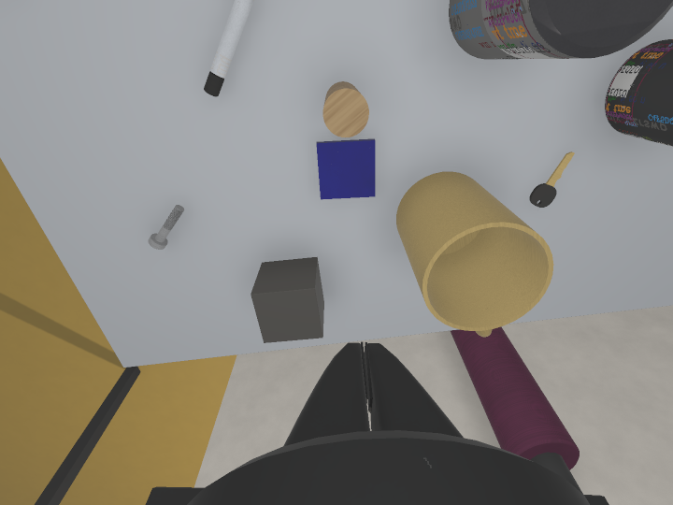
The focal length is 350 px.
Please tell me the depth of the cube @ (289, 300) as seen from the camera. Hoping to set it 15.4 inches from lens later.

11.7 inches

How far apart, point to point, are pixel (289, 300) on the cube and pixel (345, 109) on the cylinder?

6.3 inches

